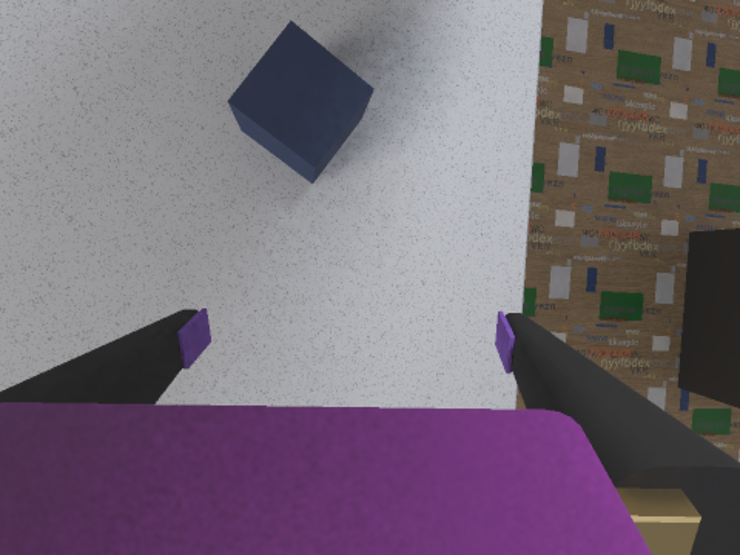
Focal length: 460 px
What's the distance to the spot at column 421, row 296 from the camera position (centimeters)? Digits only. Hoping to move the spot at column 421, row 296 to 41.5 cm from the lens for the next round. 33.1
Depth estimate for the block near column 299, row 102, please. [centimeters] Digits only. 25.8
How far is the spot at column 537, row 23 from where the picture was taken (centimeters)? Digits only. 33.5
